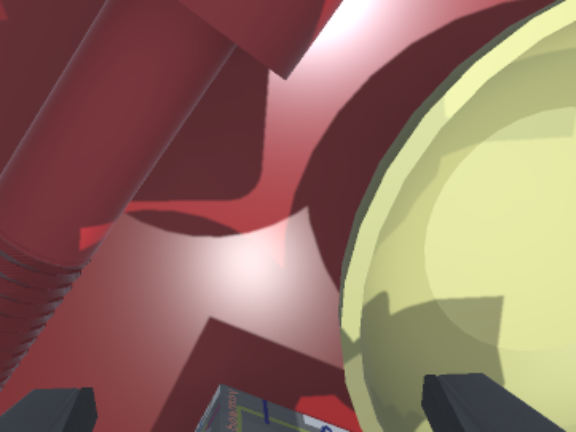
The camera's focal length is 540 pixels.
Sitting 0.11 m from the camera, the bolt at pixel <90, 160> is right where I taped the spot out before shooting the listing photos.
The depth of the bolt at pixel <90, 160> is 0.11 m.
